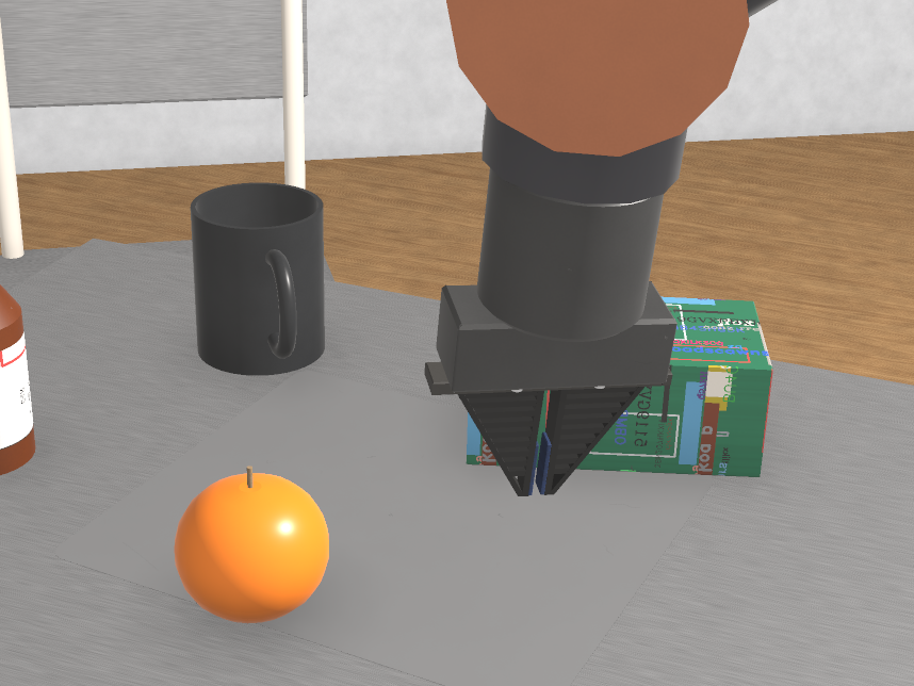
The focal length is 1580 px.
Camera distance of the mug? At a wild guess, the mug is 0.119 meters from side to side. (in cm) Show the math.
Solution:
Actual size: about 7.6 cm
Edges: (194, 279), (322, 278)
Apparent size = sqrt((322 - 194)^2 + (279 - 278)^2) = 128 px
Depth = focal length * actual size / apparent size = 1580 * 7.6 / 128 = 93.8 cm
